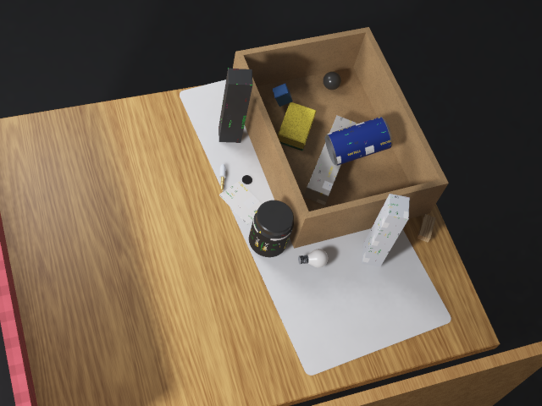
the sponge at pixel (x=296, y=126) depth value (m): 1.77
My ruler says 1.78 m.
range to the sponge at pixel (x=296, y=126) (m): 1.78
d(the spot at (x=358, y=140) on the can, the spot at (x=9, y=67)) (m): 1.54
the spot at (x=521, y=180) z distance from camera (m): 2.86
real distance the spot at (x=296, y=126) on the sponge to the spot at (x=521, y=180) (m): 1.34
